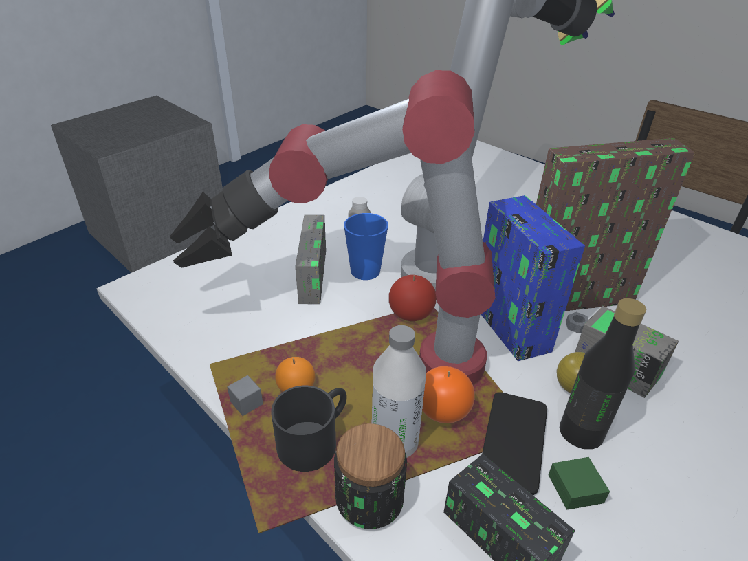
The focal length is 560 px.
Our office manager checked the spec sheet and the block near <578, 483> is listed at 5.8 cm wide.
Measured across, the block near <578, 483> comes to 5.8 cm.
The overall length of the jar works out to 12.6 cm.
